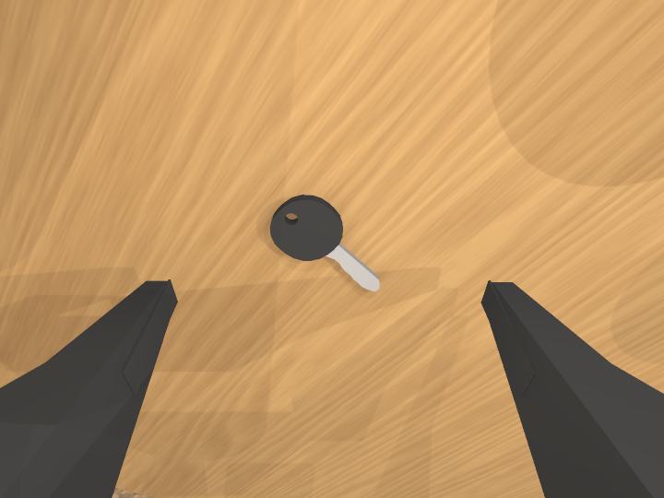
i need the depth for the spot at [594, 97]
~9.5 cm.
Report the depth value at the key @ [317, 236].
~11.5 cm.
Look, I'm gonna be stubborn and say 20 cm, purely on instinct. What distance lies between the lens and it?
~11.5 cm.
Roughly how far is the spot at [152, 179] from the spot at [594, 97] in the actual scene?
~11.8 cm.
